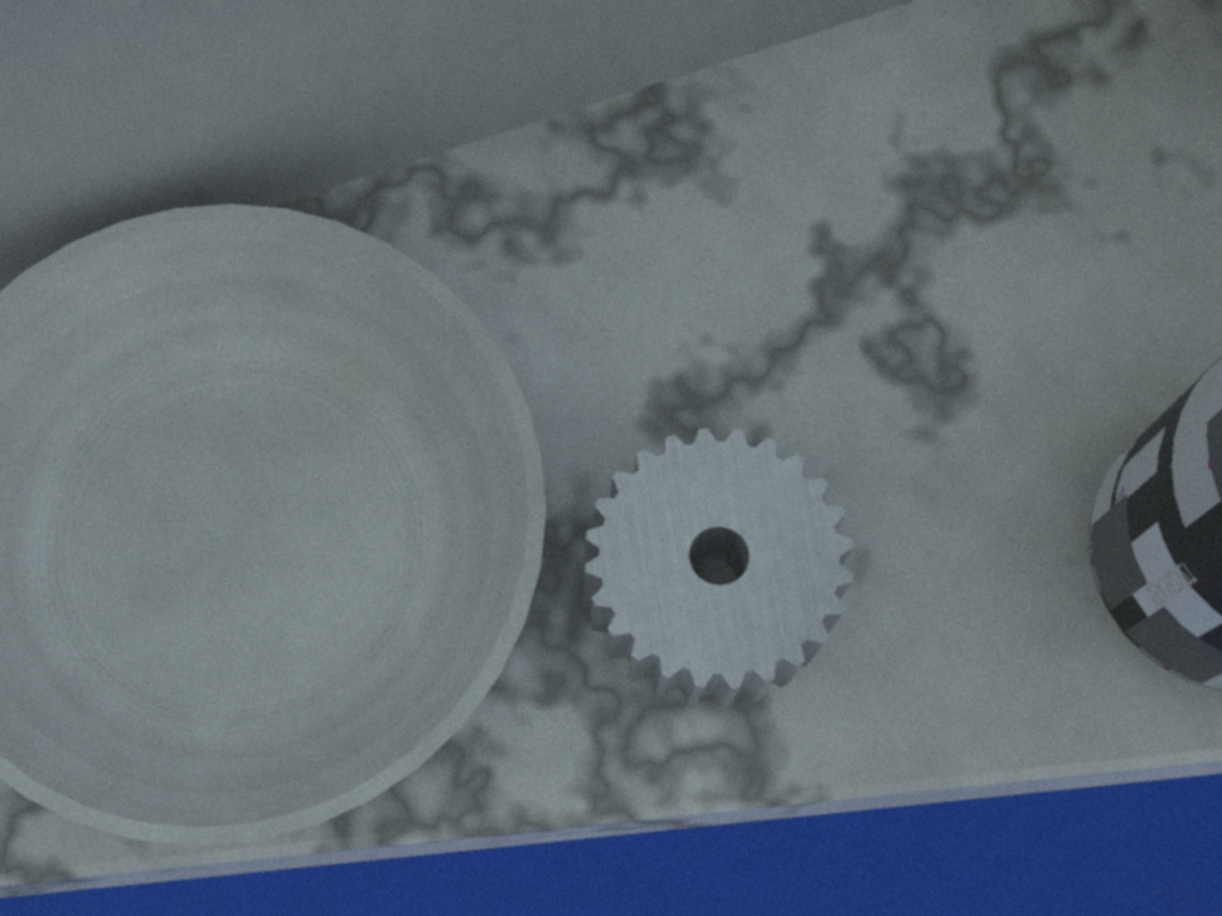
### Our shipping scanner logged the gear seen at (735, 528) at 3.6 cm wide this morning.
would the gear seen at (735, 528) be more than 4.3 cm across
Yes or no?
No.

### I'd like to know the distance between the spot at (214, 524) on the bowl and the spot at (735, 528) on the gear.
7.7 cm.

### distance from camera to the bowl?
26.3 cm.

